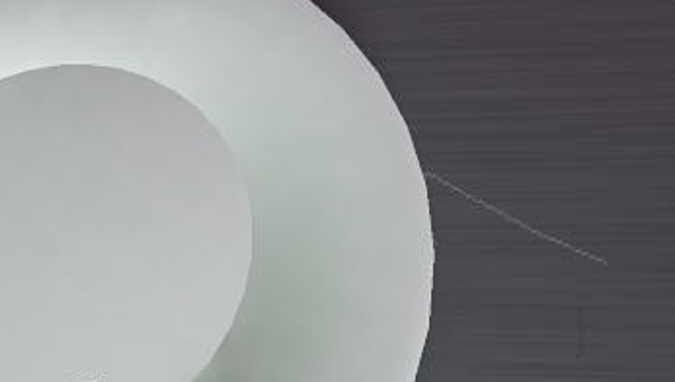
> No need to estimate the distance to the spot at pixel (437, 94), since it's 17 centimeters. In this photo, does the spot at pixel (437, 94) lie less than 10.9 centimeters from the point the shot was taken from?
no
